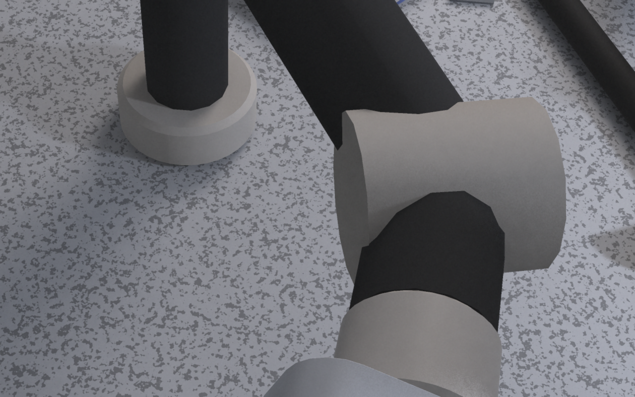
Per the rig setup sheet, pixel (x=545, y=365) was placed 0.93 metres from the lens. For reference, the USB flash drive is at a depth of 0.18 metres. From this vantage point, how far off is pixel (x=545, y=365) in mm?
930 millimeters
